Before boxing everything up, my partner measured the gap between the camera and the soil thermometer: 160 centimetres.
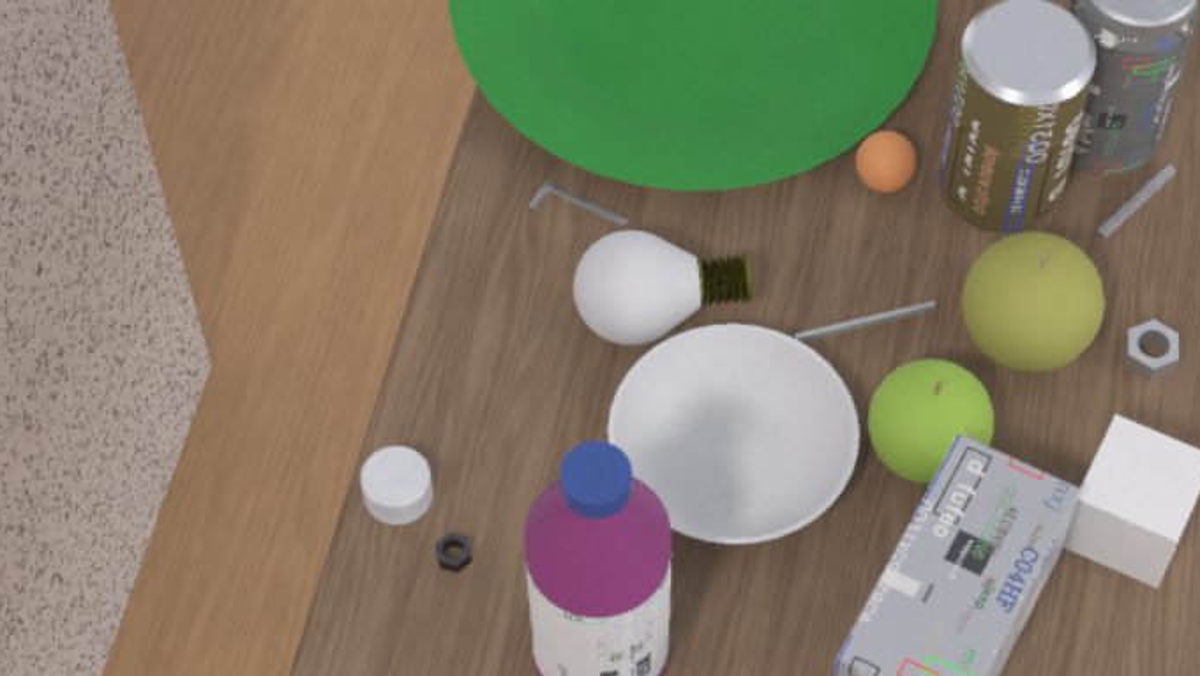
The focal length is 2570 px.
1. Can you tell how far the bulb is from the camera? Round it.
126 centimetres
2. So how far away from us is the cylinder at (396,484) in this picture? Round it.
124 centimetres
